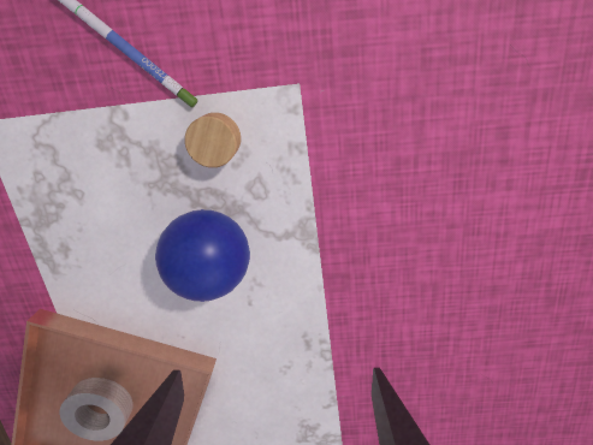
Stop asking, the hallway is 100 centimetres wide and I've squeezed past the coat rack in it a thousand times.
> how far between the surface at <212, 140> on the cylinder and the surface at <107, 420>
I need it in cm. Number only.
29.8
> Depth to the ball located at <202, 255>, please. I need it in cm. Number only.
26.9
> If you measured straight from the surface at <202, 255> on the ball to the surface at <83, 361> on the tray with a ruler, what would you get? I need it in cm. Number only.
20.4
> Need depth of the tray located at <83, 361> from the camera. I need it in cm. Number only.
38.3
